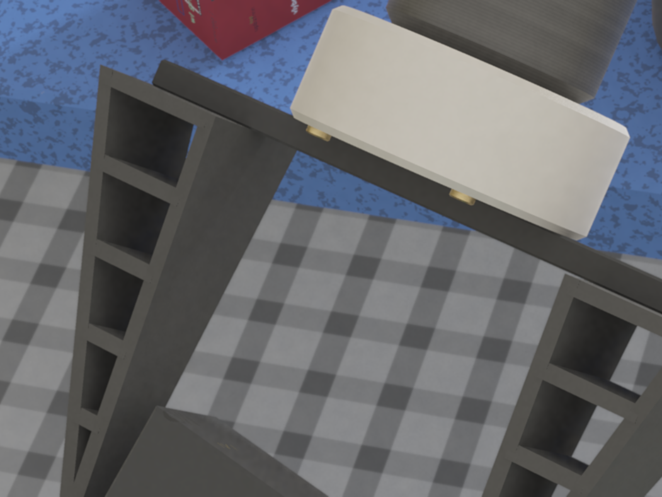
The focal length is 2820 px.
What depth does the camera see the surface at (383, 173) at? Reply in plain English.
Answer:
The range from the camera to the surface at (383, 173) is 55.9 cm.
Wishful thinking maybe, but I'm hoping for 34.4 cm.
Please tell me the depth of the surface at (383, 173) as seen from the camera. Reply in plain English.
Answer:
Seen from the camera, the surface at (383, 173) lies at a depth of 55.9 cm.
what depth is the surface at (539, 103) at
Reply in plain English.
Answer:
The depth at the surface at (539, 103) is 52.8 cm.
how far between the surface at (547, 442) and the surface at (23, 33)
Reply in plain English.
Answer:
A straight line from the surface at (547, 442) to the surface at (23, 33) would be 33 cm long.
